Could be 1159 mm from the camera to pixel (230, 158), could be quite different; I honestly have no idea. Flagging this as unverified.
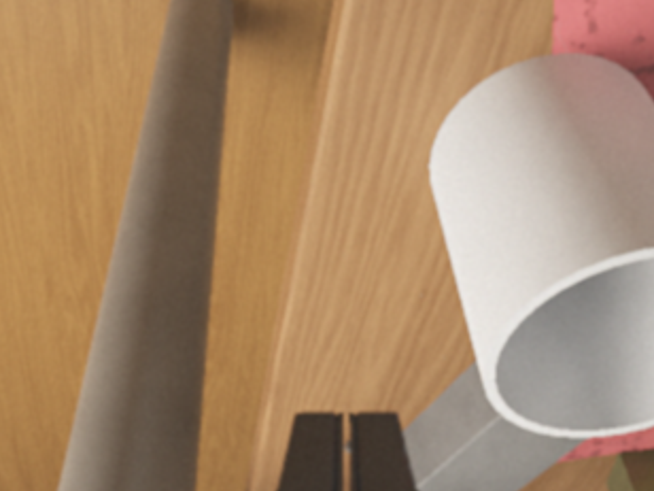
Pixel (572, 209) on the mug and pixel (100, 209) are 1163 mm apart.
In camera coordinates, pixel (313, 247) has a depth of 300 mm.
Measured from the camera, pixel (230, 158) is 1202 mm away.
